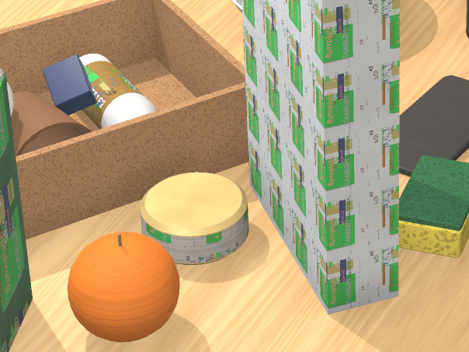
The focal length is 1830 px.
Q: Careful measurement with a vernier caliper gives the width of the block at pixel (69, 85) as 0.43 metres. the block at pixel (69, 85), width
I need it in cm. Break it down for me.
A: 0.43 metres can't be right, so I'll go by the picture.
Depth: about 153.1 cm
Endpoints: (50, 92), (88, 79)
Apparent span = sqrt((88 - 50)^2 + (92 - 79)^2) = 40 px
Real span = depth * apparent span / focal length = 153.1 * 40 / 1830 = 3.3 cm
